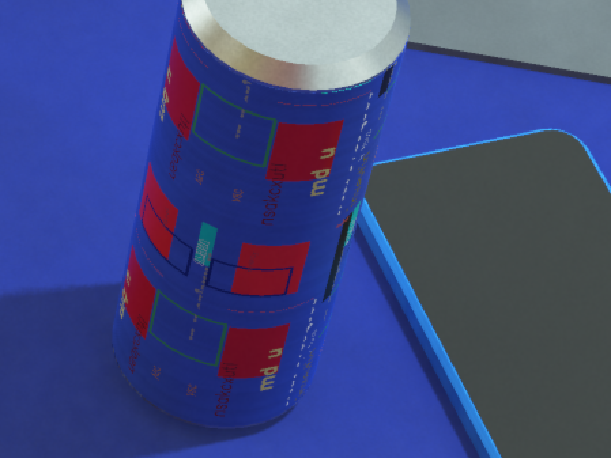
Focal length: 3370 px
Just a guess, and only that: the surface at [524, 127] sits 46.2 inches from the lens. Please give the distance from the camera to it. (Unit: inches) 36.9
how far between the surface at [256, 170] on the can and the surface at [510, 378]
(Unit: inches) 4.9
